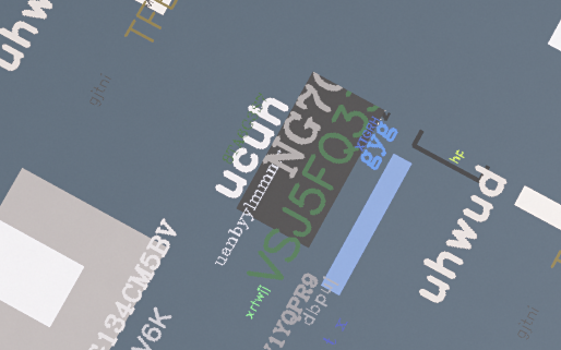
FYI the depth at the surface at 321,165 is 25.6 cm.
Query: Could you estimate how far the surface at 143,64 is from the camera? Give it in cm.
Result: 25.9
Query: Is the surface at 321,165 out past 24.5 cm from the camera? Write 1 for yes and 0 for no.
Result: 1
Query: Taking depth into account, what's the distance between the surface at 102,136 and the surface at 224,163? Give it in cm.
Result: 1.6
